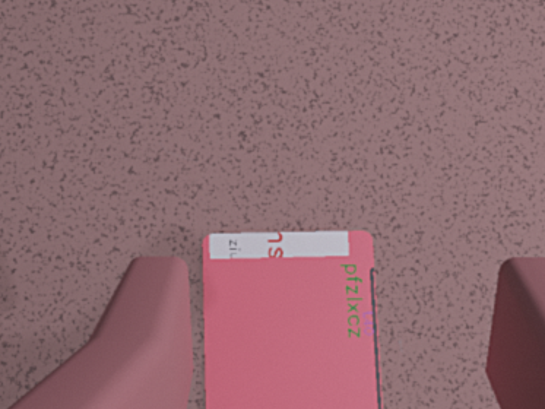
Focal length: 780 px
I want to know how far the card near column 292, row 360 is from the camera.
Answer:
239 mm
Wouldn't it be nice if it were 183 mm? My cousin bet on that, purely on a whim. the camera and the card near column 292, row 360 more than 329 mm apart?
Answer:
no
